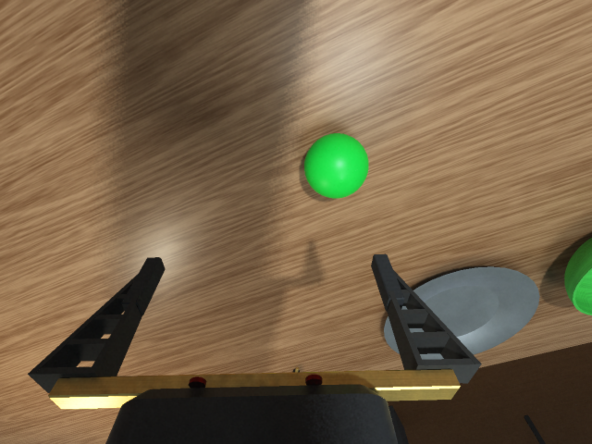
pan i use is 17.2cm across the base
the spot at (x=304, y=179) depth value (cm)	29.7
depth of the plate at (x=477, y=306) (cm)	42.1
